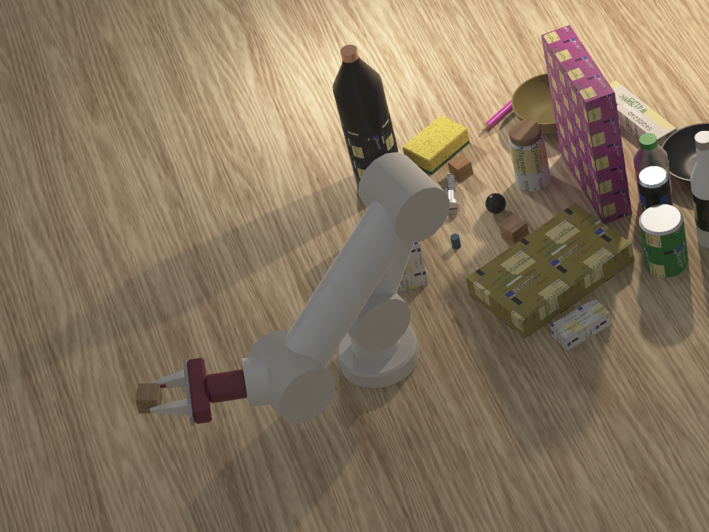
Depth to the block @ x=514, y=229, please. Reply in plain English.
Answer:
Around 3.97 meters.
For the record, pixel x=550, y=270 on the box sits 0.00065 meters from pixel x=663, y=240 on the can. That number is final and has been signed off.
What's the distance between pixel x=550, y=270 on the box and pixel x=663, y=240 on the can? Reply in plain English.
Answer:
0.00065 meters can't be right. It looks like about 0.2 meters.
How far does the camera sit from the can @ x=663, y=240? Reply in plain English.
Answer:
Close to 3.8 meters.
